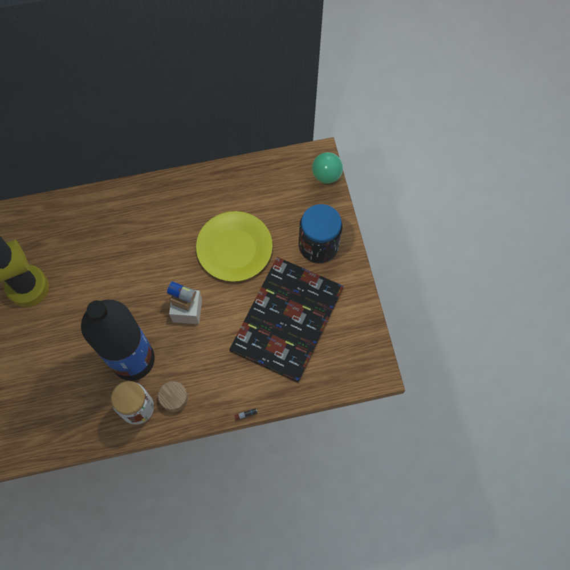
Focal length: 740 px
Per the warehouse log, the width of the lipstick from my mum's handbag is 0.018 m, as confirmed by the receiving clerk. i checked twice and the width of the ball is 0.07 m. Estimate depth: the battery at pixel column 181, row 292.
1.5 m
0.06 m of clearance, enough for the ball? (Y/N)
N
